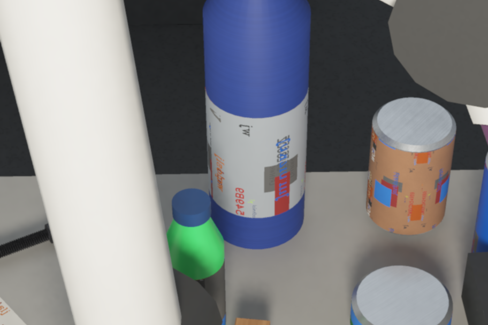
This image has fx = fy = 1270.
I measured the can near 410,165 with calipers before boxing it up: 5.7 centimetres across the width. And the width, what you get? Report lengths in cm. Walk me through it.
Physical size = 5.7 cm (as stated)
So the width is 5.7 cm.
